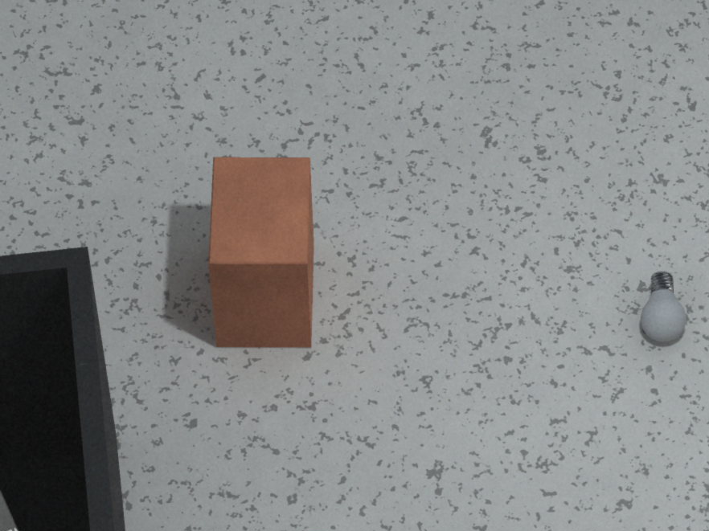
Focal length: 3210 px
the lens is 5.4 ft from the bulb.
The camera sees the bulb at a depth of 5.4 ft.
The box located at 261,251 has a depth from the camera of 5.2 ft.
